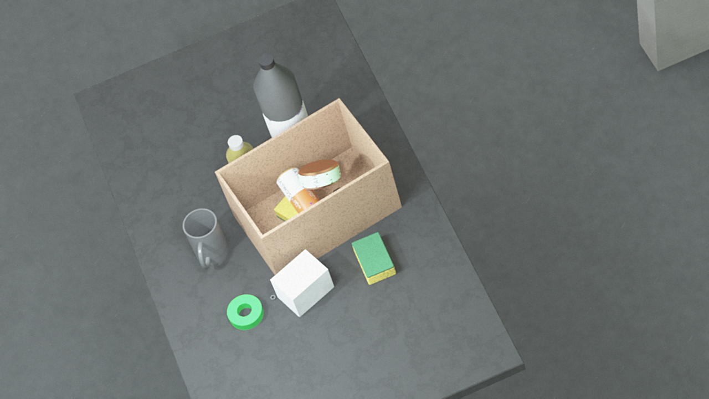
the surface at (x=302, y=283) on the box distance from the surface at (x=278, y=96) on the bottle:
0.39 m
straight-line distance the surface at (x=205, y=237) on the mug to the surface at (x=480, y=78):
1.31 m
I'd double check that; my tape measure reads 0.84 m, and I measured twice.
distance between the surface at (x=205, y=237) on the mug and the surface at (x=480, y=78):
0.84 m
